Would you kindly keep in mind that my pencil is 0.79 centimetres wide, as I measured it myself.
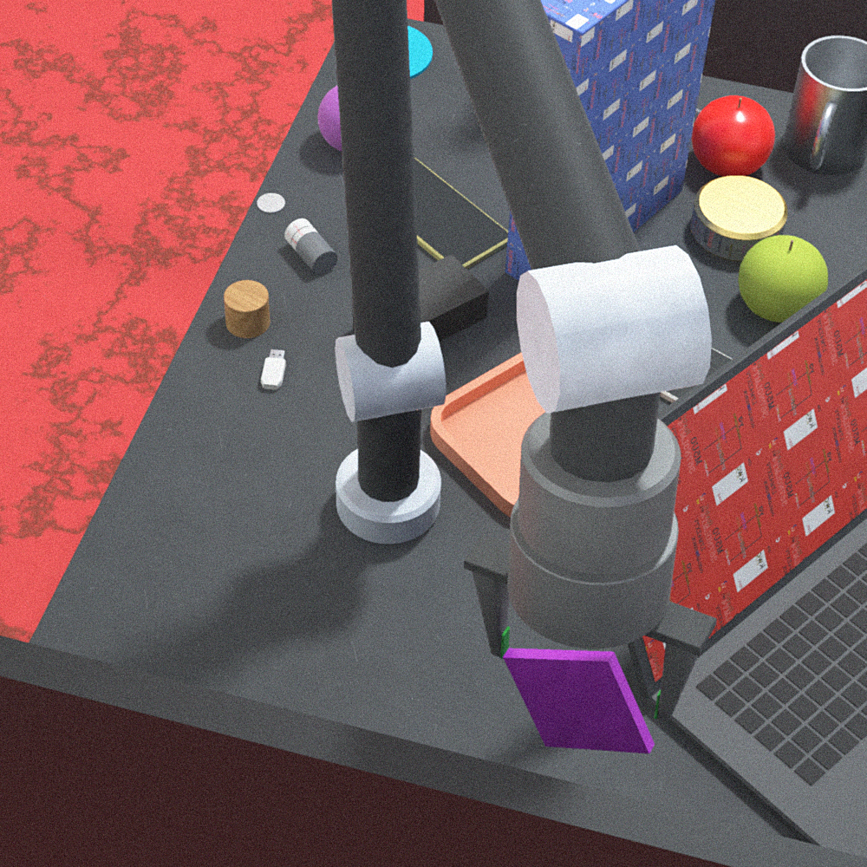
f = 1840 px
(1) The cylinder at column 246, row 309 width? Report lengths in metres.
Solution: 0.04 m.
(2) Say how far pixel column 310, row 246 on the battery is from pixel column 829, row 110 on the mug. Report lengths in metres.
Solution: 0.49 m.
